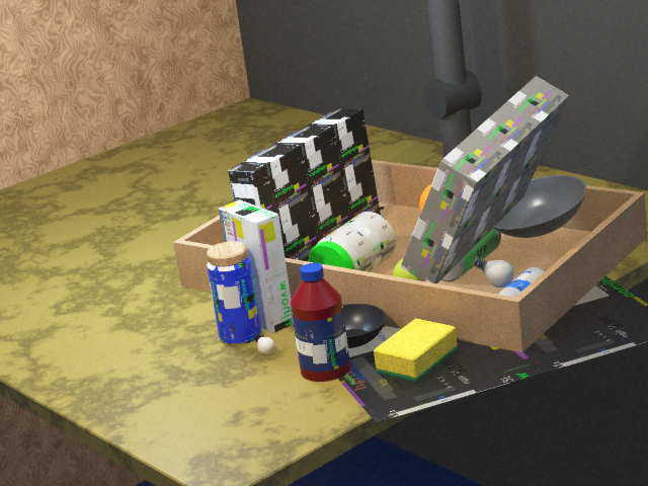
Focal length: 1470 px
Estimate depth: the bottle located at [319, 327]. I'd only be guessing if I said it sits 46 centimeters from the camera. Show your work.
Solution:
True size ≈ 6.5 cm
Edges: (294, 325), (343, 318)
Size in pixels = √((343 − 294)² + (325 − 318)²) = 49 px
Distance = focal length × true size / size in pixels = 1470 × 6.5 / 49 = 195.0 cm
